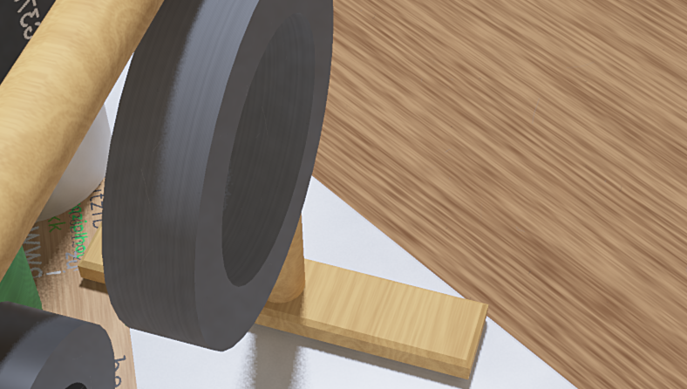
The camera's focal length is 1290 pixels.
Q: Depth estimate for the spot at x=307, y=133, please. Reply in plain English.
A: 15.3 in, roughly.
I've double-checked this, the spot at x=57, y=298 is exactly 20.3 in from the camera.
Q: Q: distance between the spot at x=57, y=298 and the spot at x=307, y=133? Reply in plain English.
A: It comes to 6.9 in.
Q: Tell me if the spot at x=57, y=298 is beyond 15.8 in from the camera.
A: yes
